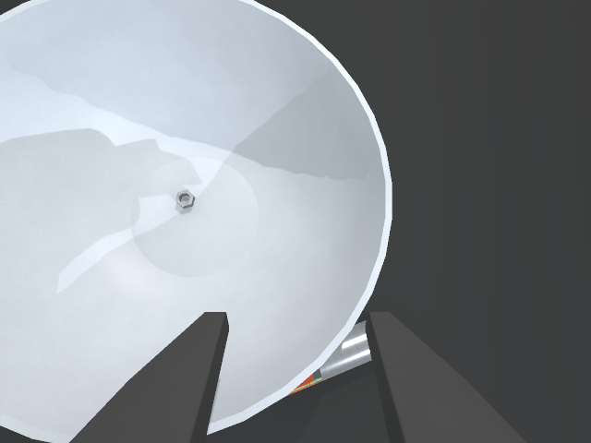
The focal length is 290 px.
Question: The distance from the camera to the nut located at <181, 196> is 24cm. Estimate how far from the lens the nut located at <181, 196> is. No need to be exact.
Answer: 24cm

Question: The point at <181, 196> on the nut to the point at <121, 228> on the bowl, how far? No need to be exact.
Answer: ~5cm

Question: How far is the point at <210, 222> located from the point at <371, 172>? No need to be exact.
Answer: ~14cm

